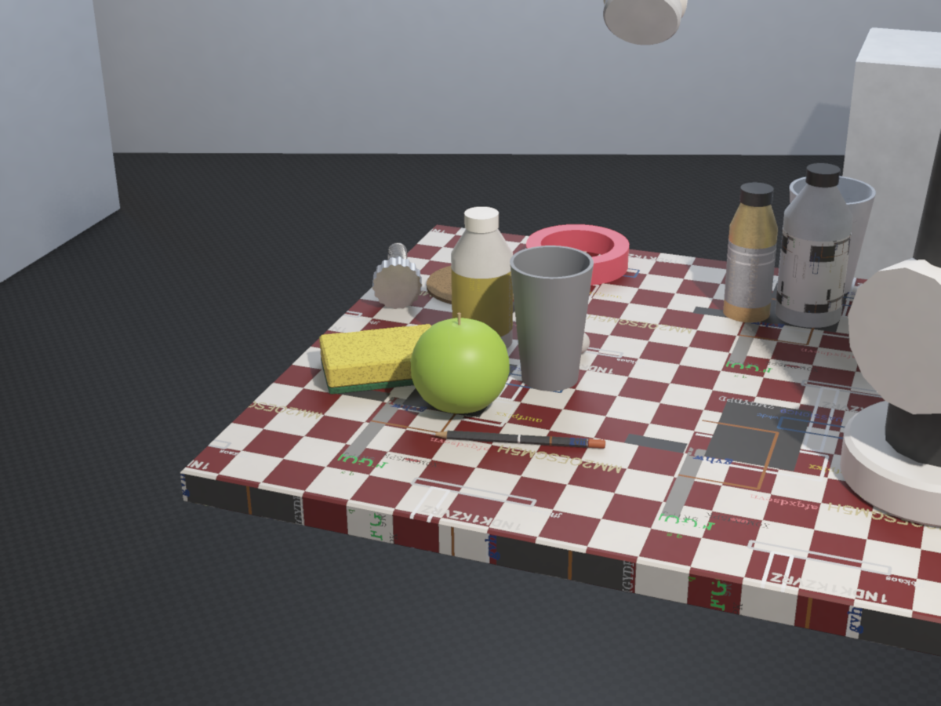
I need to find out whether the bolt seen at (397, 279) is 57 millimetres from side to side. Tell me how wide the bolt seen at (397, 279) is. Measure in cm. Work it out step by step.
Distance ≈ 135.5 cm
Endpoints: (378, 265), (420, 292)
Apparent size = √((420 - 378)² + (292 - 265)²) = 50 px
Focal length ≈ 1400 px
Actual size = distance × apparent size / focal length = 135.5 × 50 / 1400 = 4.8 cm
